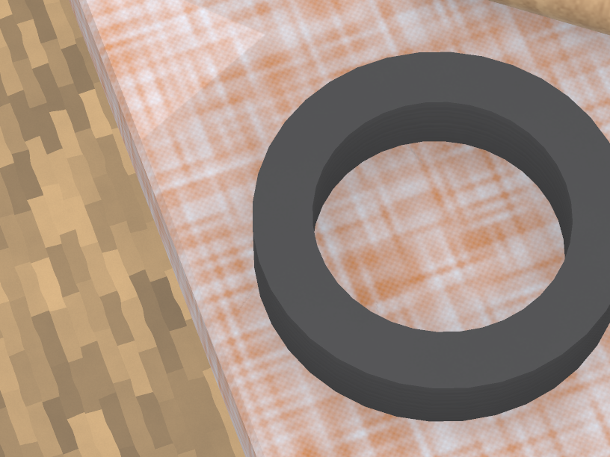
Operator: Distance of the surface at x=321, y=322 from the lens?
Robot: 70 cm.
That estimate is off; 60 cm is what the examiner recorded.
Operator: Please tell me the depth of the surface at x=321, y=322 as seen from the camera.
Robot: 60 cm.
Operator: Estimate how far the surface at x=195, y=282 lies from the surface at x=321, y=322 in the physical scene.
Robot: 4 cm.
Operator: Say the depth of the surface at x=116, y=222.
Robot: 130 cm.
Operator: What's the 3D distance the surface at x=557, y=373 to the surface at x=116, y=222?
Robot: 72 cm.
